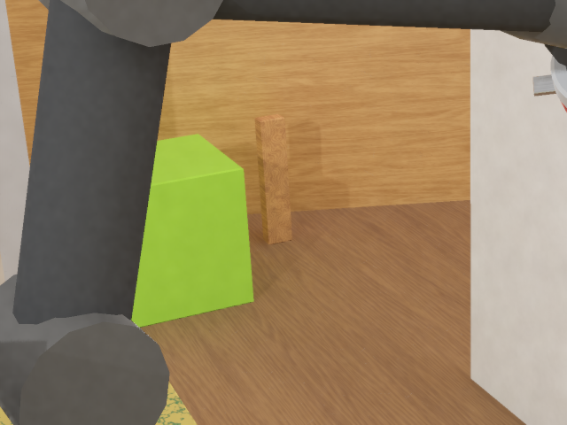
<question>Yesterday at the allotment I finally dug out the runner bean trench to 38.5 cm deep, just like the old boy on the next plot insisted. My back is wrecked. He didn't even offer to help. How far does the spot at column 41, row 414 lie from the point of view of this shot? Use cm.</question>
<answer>69.1 cm</answer>
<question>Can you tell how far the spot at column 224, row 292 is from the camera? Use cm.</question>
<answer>300.2 cm</answer>
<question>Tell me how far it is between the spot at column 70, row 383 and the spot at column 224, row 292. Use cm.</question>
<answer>230.9 cm</answer>
